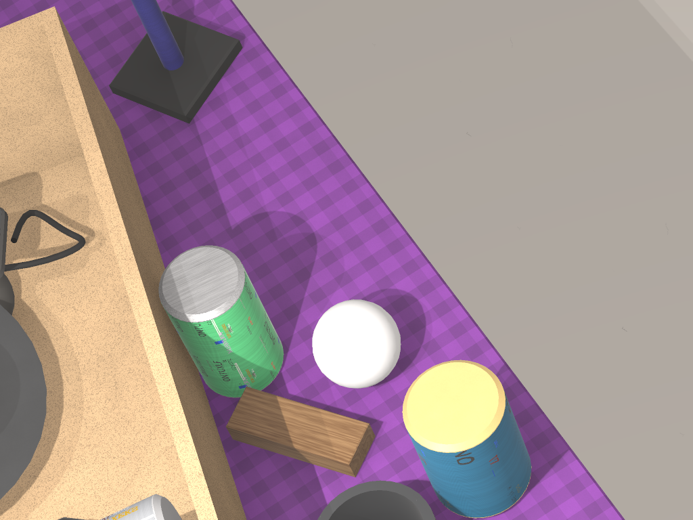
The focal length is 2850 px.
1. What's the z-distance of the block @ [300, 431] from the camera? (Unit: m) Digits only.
2.12
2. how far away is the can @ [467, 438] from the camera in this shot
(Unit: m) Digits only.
1.99
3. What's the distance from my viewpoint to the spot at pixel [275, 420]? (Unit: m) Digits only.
2.14
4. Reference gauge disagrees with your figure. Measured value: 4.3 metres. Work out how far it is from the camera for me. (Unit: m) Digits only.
4.3
